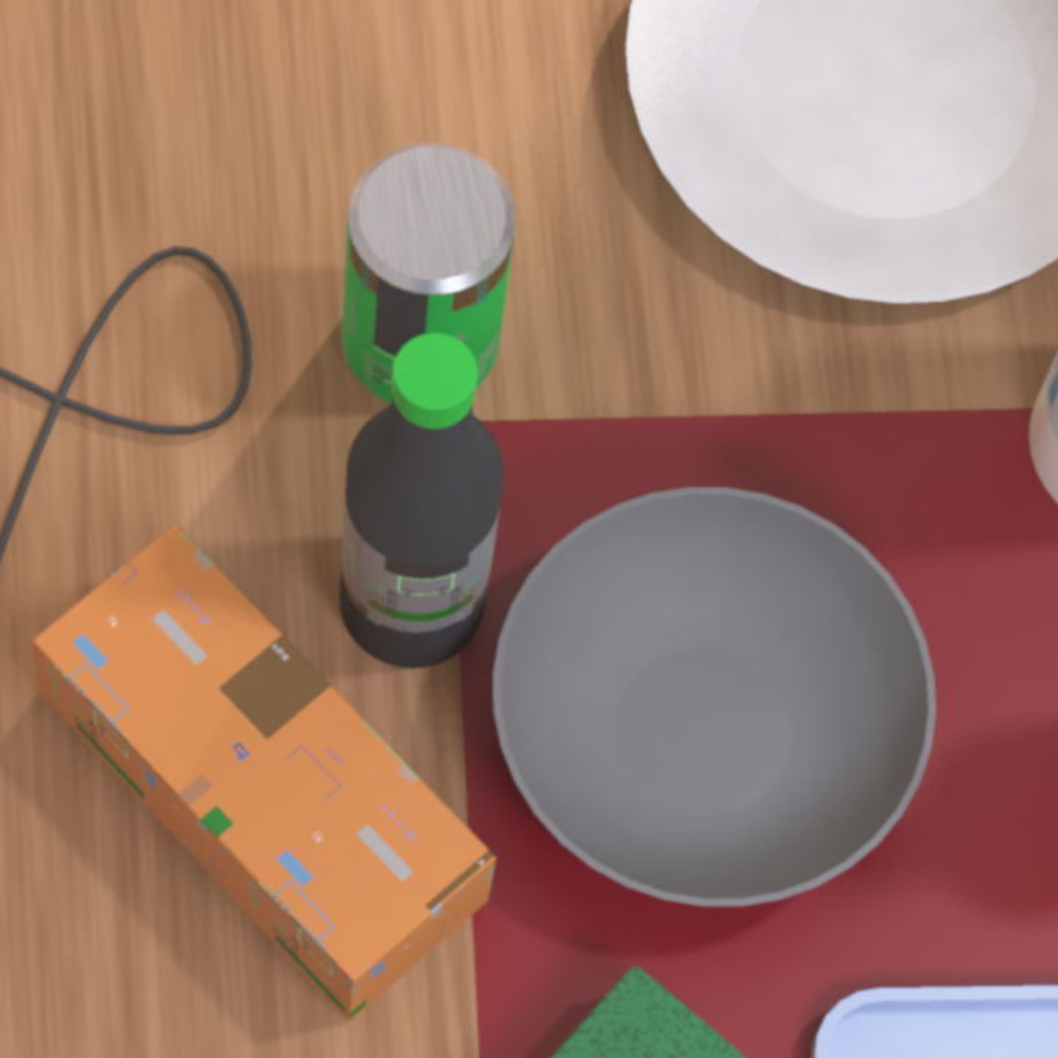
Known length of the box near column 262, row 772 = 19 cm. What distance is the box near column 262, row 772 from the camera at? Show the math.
Actual size ≈ 19.0 cm (given)
Endpoints: (94, 590), (431, 949)
Size in pixels = √((431 - 94)² + (949 - 590)²) = 492 px
Focal length ≈ 4140 px
Distance = focal length · actual size / size in pixels = 4140 · 19.0 / 492 = 159.9 cm
